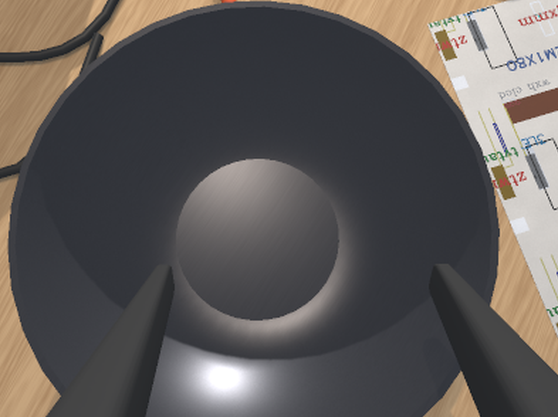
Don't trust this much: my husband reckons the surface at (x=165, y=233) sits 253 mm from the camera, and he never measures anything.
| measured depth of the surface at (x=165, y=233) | 228 mm |
